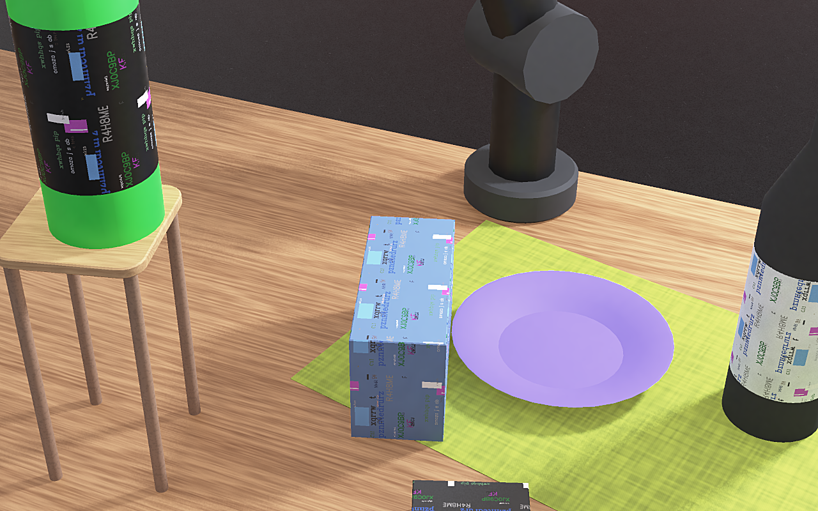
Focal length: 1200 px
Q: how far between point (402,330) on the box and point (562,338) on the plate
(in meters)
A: about 0.195 meters
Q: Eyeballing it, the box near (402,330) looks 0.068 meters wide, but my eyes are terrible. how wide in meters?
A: about 0.072 meters
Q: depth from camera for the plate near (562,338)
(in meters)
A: about 1.01 meters
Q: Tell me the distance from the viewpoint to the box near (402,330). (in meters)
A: about 0.87 meters
